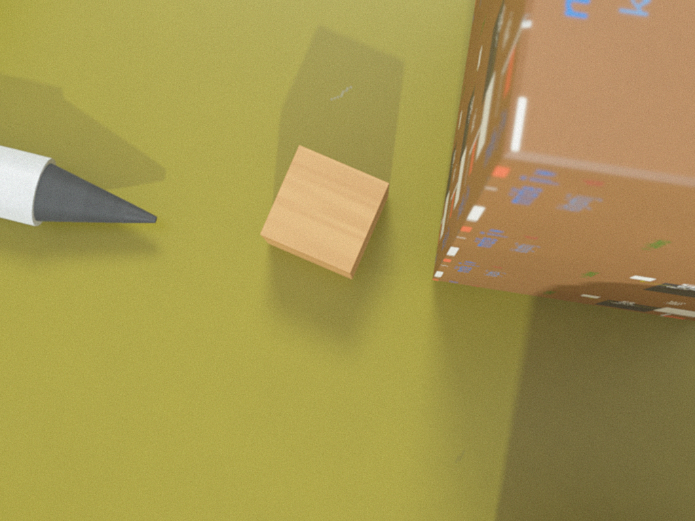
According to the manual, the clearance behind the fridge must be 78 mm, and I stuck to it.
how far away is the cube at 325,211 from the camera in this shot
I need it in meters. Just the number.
0.316

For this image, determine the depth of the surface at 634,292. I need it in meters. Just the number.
0.278

